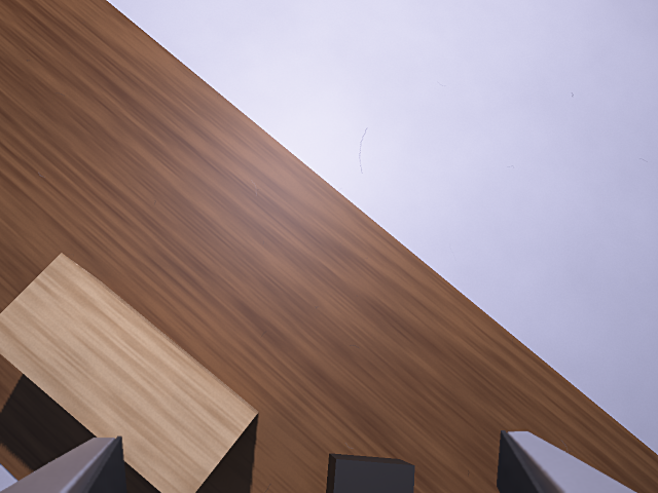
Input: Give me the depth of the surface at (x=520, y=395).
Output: 29.2 centimeters.
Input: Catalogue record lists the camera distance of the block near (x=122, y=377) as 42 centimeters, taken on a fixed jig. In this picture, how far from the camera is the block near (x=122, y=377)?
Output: 42 centimeters, going by the figure you gave.
